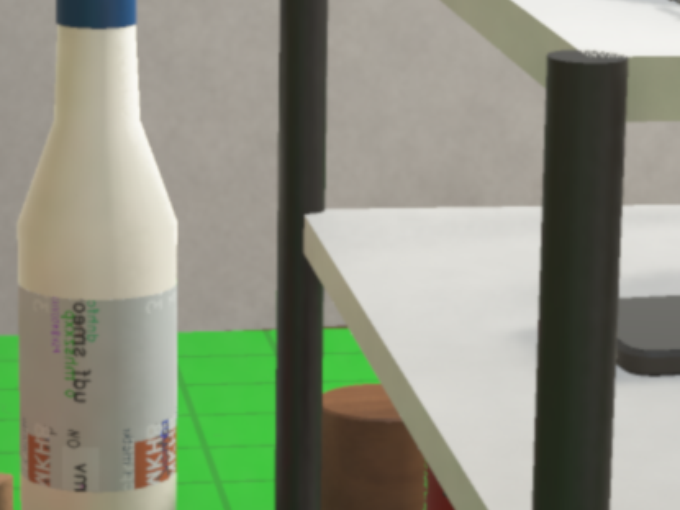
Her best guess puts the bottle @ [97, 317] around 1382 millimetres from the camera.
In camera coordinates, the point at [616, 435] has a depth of 853 millimetres.
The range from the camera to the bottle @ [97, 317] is 1139 millimetres.
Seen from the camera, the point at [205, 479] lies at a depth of 1306 millimetres.
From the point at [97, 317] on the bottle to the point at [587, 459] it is 486 millimetres.
